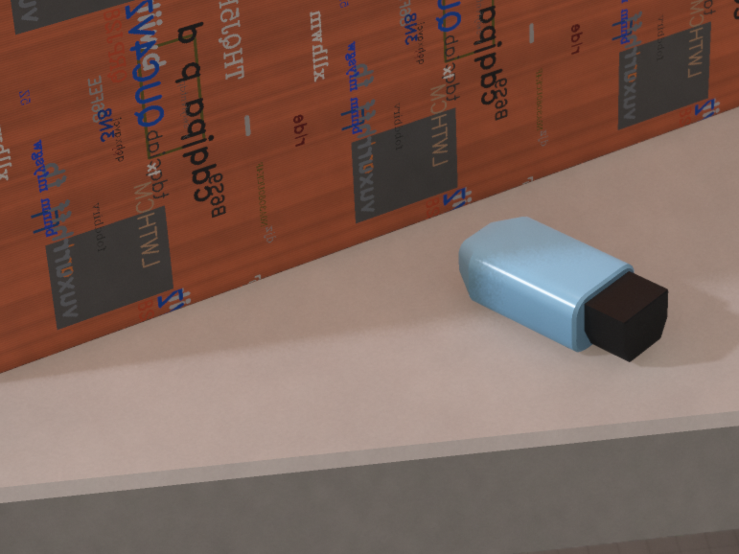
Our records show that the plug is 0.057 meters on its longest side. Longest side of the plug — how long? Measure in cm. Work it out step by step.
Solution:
Real span ≈ 5.7 cm, as given
So the length is 5.7 cm.
